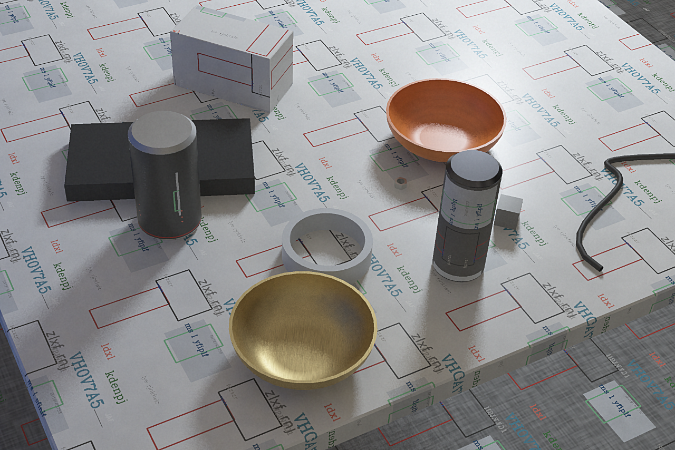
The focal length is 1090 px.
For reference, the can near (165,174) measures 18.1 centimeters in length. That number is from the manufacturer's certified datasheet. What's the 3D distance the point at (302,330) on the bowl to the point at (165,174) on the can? 27.4 centimeters
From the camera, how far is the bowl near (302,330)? 141 centimeters
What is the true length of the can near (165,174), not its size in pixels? 18.1 centimeters
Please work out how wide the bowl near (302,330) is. 18.4 centimeters
